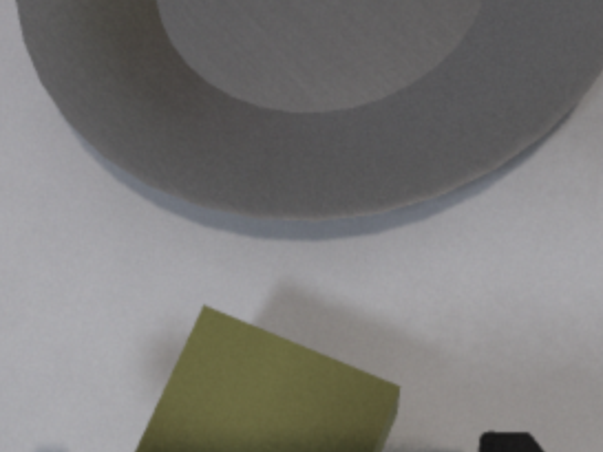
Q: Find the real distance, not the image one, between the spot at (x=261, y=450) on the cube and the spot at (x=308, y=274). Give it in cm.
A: 6.9 cm
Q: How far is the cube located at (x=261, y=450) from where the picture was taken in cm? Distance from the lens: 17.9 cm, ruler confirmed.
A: 17.9 cm
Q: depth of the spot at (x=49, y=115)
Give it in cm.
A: 26.6 cm
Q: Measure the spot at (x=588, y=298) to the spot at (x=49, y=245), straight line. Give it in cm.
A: 15.3 cm
